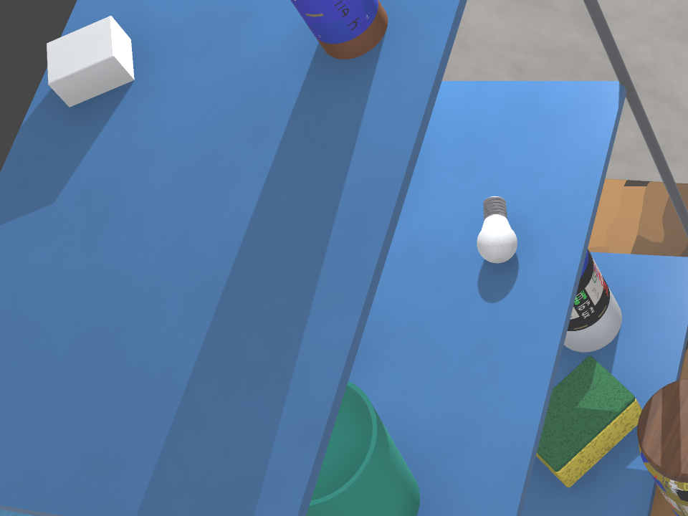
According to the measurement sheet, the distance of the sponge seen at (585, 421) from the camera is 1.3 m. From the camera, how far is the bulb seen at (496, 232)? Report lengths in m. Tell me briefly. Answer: It's 1.114 m away.
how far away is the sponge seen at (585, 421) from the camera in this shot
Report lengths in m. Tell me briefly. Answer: The depth is 1.3 m.
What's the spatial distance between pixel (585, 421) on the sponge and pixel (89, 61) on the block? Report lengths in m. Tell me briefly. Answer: 0.557 m
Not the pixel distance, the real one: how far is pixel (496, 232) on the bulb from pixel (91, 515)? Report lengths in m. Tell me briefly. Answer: 0.411 m
